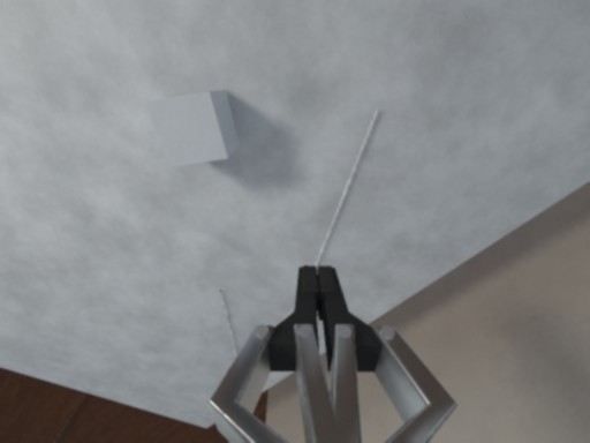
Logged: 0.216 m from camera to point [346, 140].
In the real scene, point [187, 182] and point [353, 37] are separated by 0.191 m, point to point.
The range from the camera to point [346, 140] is 0.216 m.
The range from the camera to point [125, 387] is 0.432 m.
